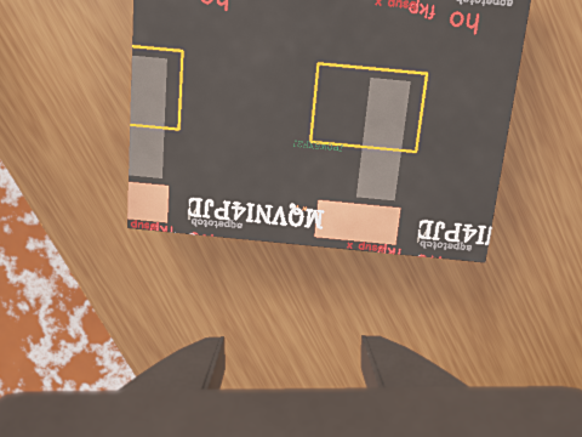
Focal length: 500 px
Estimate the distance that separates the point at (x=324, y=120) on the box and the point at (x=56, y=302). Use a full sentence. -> Taking depth into account, the point at (x=324, y=120) on the box and the point at (x=56, y=302) are 950 millimetres apart.
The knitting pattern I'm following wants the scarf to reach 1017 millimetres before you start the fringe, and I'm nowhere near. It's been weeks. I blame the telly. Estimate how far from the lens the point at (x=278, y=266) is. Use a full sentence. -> The point at (x=278, y=266) is at a depth of 429 millimetres.
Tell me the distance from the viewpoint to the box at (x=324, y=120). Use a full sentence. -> The z-distance from the camera to the box at (x=324, y=120) is 338 millimetres.
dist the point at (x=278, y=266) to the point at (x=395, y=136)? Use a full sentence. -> The distance from the point at (x=278, y=266) to the point at (x=395, y=136) is 155 millimetres.
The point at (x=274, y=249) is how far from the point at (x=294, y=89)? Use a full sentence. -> Measured in 3D, the distance from the point at (x=294, y=89) to the point at (x=274, y=249) is 146 millimetres.
